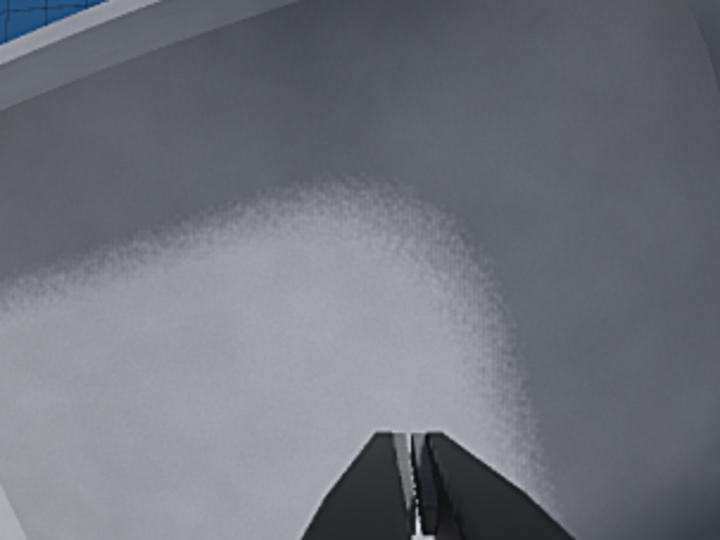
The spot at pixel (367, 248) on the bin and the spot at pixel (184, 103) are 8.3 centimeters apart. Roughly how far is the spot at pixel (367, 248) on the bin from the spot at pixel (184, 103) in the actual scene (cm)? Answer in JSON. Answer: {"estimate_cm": 8.3}
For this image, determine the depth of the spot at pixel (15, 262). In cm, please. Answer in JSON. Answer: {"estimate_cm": 26.8}
